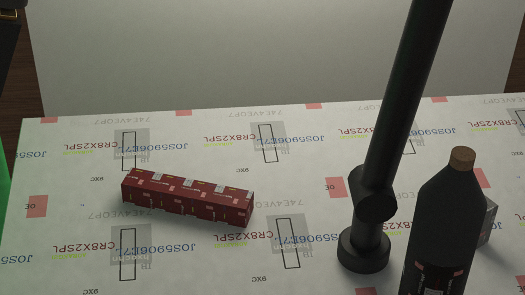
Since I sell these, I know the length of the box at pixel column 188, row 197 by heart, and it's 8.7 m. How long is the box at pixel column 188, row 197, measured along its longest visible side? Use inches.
I think there's been a mix-up: it looks like 8.7 inches, not 8.7 m.
